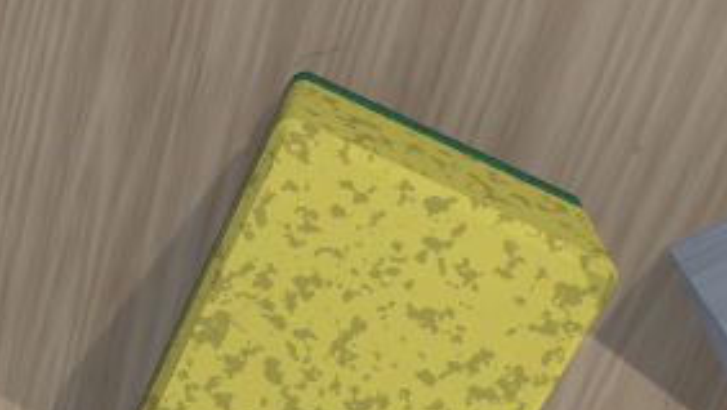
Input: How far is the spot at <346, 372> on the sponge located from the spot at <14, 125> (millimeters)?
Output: ~79 mm
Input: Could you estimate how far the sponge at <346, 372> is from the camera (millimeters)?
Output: It's roughly 173 mm from the lens.
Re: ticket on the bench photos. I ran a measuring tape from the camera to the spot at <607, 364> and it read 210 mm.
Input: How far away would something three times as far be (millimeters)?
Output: That comes to 630 mm.
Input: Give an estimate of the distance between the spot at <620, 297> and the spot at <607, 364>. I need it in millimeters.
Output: I get 15 mm.
